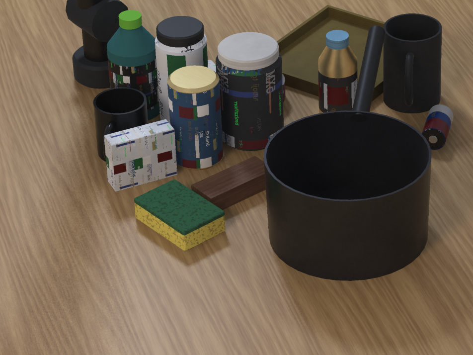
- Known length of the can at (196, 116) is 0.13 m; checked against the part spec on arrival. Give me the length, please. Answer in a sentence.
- Along its longest axis, the can at (196, 116) measures 0.13 m.
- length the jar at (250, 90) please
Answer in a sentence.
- Along its longest axis, the jar at (250, 90) measures 0.15 m.
